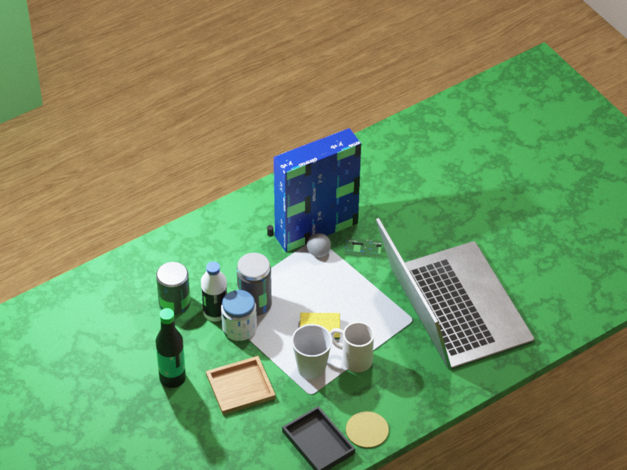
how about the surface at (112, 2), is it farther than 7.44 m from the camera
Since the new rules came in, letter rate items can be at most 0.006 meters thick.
no
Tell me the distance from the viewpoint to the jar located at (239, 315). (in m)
approx. 3.92 m
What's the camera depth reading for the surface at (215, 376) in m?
approx. 3.92 m
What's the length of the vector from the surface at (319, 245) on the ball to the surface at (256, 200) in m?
approx. 0.25 m
